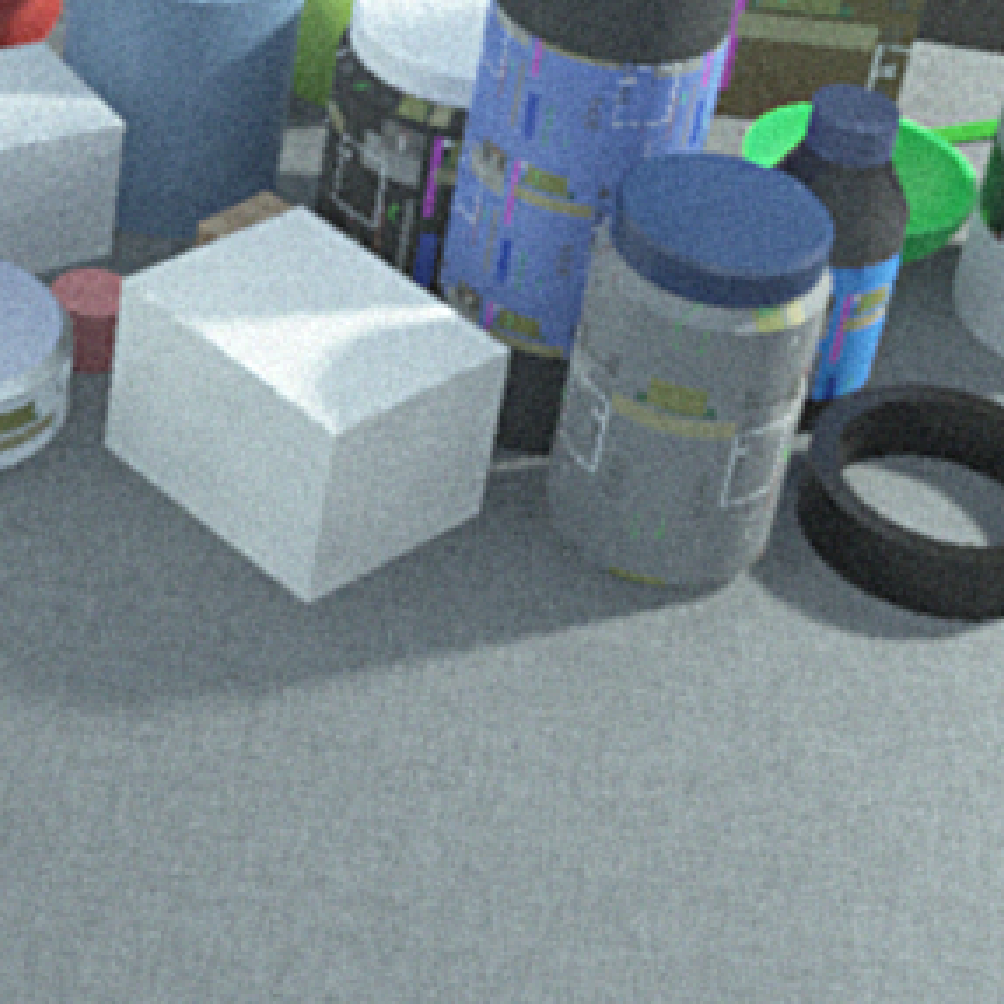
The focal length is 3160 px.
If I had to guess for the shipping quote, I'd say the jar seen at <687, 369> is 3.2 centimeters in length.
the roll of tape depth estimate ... 98.8 centimeters.
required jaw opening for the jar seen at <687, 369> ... 7 centimeters.
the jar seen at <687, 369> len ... 13.5 centimeters.
